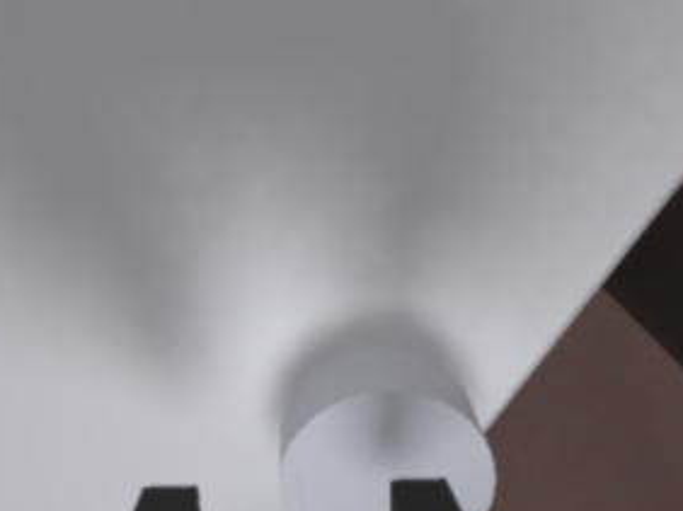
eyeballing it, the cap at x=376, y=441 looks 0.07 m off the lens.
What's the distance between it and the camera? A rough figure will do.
Roughly 0.13 m from the viewpoint.
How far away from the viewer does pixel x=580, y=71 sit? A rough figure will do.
Around 0.13 m.
